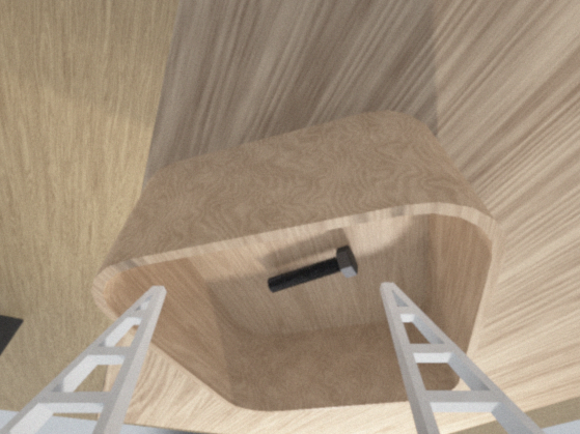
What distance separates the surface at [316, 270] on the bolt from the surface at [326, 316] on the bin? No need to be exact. 9 cm.
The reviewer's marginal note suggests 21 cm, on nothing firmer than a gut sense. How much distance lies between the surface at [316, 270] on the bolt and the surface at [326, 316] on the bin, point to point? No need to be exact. 9 cm.
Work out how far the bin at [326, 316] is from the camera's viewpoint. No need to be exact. 28 cm.
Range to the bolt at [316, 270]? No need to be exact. 22 cm.
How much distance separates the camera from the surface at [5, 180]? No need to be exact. 120 cm.
